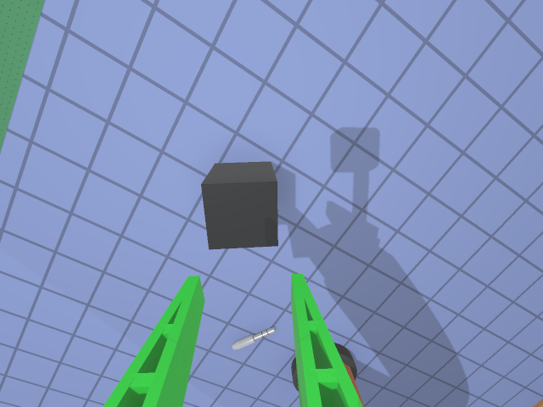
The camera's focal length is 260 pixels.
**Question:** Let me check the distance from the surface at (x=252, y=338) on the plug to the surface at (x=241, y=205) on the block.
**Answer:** Estimated: 222 mm.

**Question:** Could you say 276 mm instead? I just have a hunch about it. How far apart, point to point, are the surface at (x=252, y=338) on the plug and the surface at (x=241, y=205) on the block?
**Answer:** roughly 222 mm

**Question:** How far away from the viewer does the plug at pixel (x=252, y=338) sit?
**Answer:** I'd say 342 mm.

